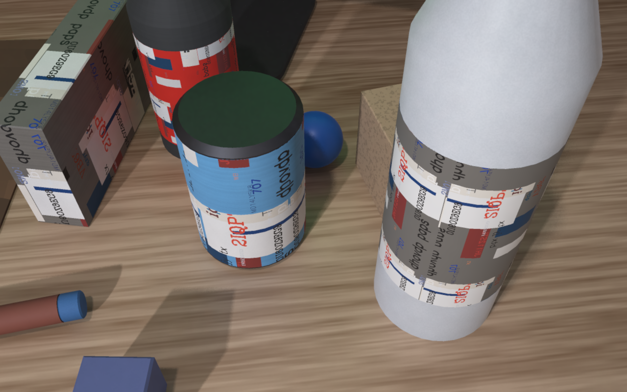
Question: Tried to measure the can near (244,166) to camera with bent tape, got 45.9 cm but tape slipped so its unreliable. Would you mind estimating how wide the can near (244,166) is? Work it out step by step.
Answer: Depth ≈ 33.4 cm
Endpoints: (187, 183), (304, 155)
Apparent size = √((304 - 187)² + (183 - 155)²) = 120 px
Focal length ≈ 570 px
Physical size = depth × apparent size / focal length = 33.4 × 120 / 570 = 7.0 cm
